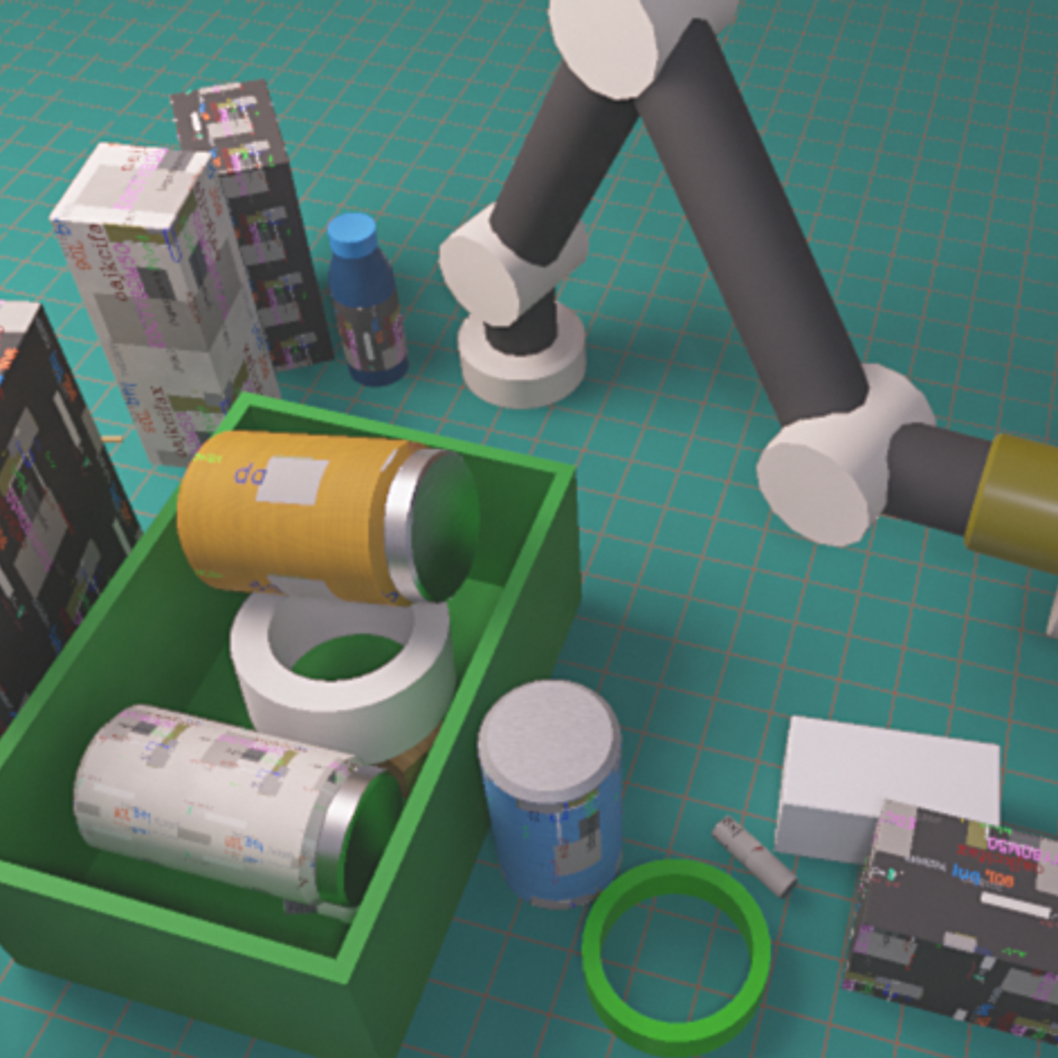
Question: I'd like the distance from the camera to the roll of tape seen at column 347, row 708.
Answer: 65.8cm

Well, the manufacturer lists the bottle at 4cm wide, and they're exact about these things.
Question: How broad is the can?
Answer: 6.3cm

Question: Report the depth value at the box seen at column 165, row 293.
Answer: 76.8cm

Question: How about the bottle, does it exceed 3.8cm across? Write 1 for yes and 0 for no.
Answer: 1

